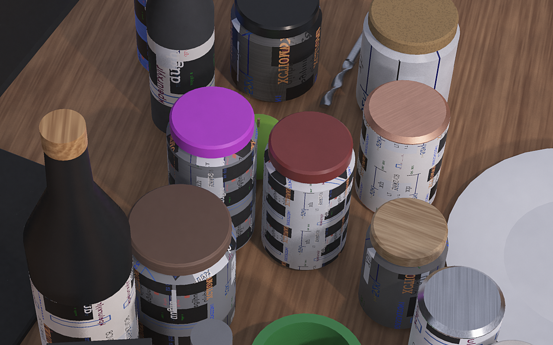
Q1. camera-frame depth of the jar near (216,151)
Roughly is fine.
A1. roughly 43 inches

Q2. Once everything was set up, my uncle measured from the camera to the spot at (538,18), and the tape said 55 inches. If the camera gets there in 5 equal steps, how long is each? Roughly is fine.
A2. 11 inches

